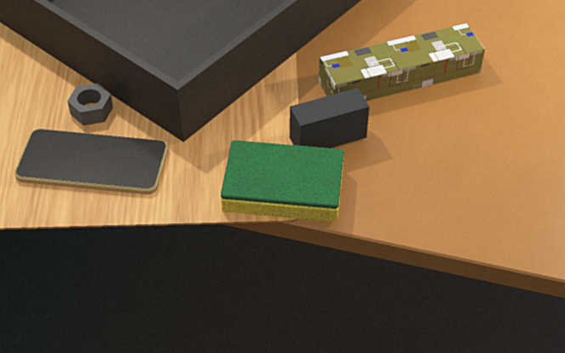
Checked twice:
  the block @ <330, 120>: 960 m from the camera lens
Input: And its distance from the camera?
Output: It looks closer to 963 mm, so I'd double-check that 960 m.
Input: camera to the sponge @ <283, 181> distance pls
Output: 931 mm
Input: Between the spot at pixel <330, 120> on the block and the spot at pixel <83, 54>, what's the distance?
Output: 275 mm
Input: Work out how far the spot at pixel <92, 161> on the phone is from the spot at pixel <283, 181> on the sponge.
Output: 195 mm
